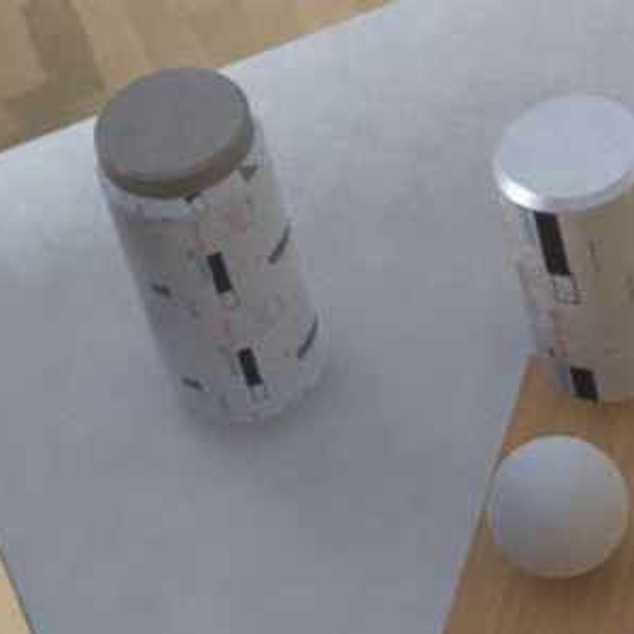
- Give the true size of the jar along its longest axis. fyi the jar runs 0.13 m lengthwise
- 0.13 m
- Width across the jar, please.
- 0.06 m
